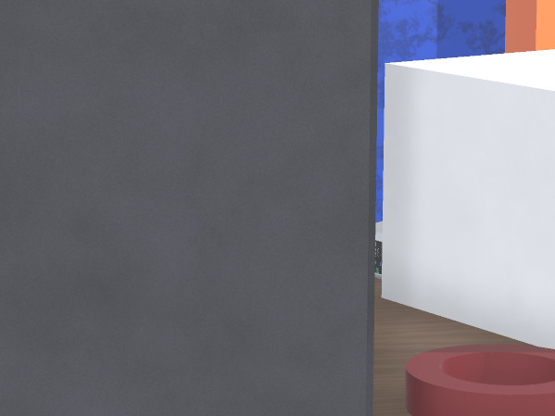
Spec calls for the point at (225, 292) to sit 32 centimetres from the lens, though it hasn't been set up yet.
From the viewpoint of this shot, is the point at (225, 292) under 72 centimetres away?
No.
